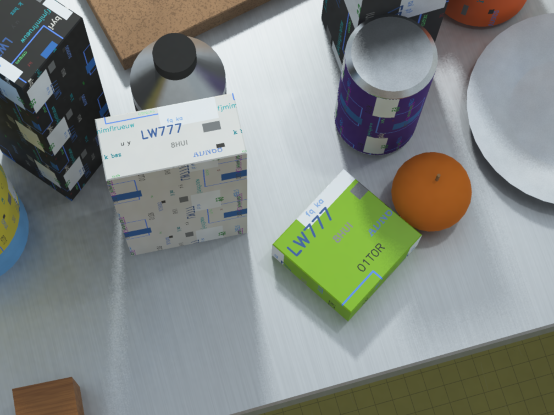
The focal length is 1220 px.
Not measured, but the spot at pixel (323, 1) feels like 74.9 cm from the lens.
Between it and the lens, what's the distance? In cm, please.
97.7
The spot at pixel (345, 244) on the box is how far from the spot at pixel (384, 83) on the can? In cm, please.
13.1
